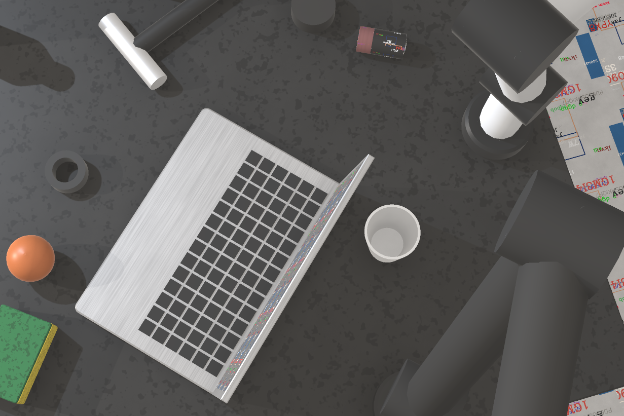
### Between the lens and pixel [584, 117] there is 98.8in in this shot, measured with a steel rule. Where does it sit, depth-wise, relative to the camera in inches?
98.8in.

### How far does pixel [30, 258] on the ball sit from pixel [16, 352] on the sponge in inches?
~4.9in.

